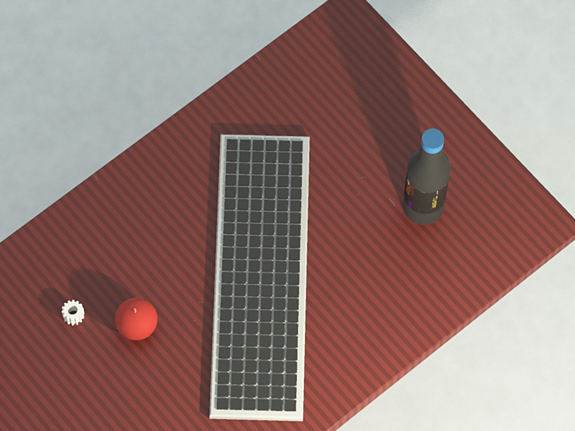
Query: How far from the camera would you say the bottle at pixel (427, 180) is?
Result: 3.54 meters
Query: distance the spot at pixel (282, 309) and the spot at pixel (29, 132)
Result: 0.94 meters
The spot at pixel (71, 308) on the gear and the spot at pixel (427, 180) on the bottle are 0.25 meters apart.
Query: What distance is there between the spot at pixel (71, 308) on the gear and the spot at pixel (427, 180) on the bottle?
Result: 0.25 meters
